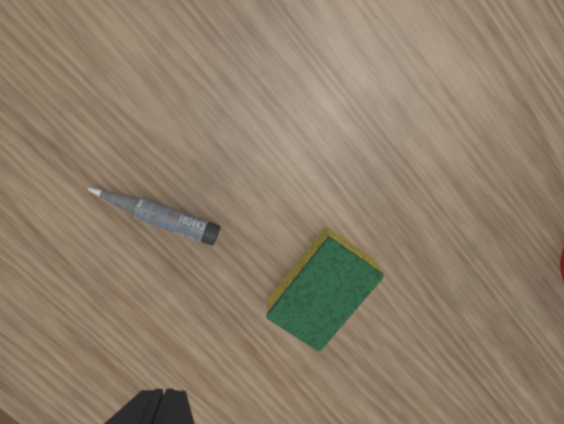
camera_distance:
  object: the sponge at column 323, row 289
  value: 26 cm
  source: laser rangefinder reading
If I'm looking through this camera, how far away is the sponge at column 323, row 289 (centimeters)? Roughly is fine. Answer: 26 cm
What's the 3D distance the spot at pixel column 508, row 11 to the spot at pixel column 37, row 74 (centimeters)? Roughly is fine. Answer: about 27 cm
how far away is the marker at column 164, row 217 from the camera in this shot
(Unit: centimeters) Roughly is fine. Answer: about 26 cm
